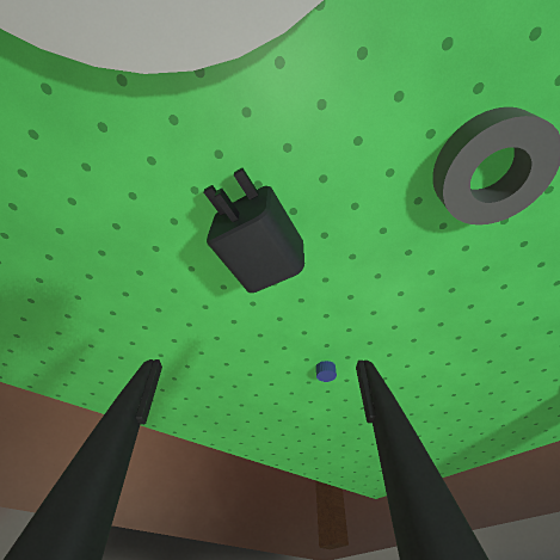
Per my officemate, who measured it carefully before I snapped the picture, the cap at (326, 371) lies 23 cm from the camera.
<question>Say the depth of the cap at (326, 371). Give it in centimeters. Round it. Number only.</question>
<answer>23</answer>
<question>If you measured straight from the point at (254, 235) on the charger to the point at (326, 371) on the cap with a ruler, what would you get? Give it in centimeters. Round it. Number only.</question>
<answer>13</answer>
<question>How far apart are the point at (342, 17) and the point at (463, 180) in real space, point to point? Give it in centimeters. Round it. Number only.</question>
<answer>8</answer>
